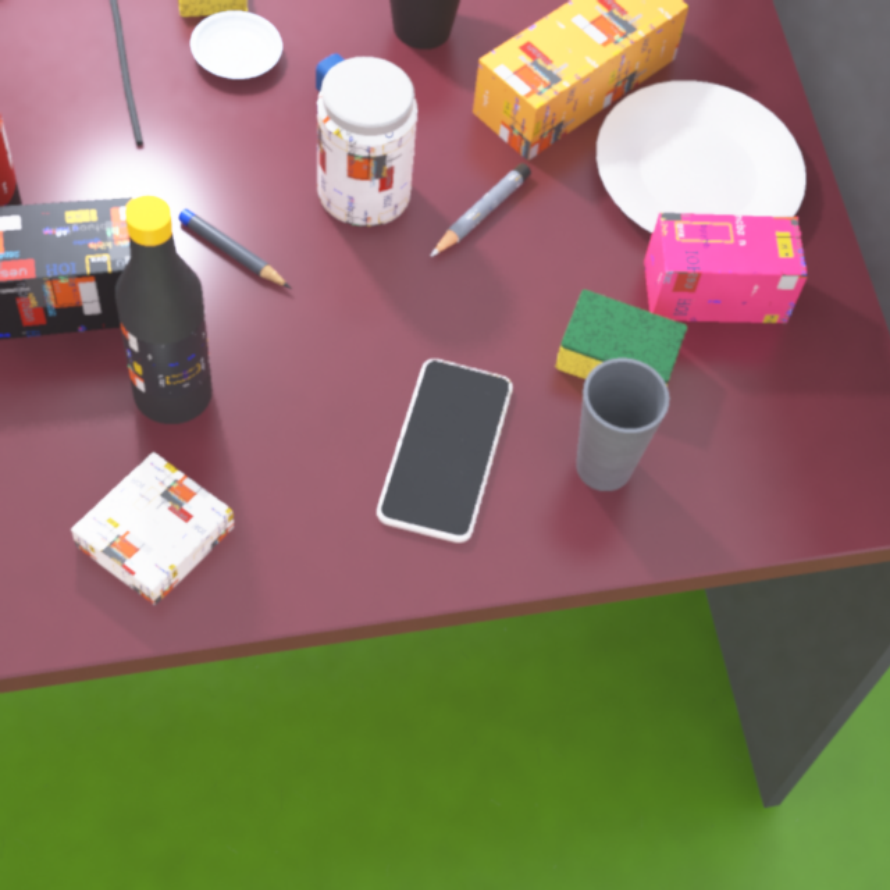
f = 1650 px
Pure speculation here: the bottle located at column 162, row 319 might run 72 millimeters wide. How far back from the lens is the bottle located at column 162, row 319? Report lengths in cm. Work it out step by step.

Real size ~ 5.8 cm
Endpoints: (119, 313), (203, 304)
Size in the image = sqrt((203 - 119)**2 + (313 - 304)**2) = 84 px
Distance = focal length * real size / size in the image = 1650 * 5.8 / 84 = 113.9 cm
